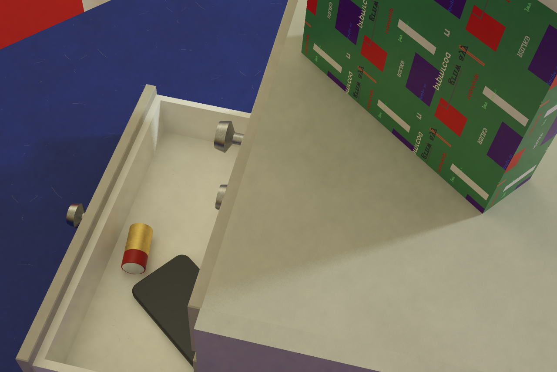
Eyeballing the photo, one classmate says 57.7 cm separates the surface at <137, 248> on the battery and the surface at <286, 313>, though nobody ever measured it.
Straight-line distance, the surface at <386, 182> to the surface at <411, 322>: 11 cm.
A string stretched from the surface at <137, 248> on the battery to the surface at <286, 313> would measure 33.8 cm.
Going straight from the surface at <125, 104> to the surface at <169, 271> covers 28.1 cm.
